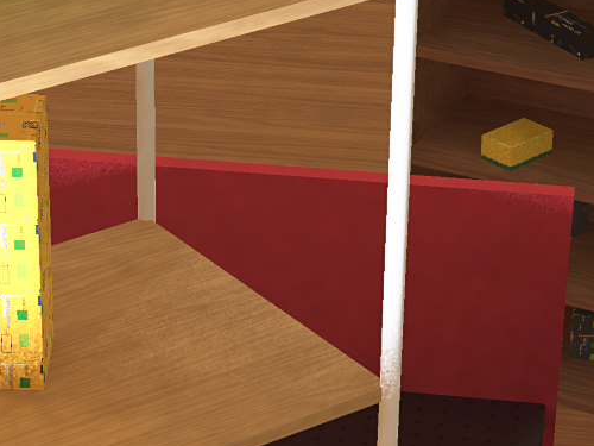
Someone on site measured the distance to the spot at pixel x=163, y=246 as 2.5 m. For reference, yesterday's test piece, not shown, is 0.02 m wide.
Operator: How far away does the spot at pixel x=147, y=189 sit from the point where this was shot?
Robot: 2.53 m
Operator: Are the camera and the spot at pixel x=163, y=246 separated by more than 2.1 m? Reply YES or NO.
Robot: YES
